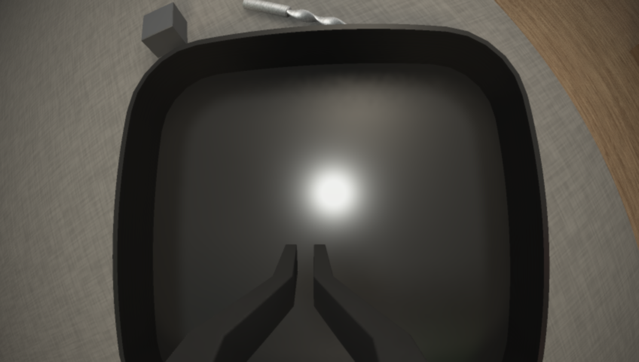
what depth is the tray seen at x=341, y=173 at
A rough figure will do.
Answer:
18 centimeters
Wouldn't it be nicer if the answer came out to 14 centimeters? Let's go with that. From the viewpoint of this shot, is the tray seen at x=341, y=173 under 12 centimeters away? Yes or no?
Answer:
no
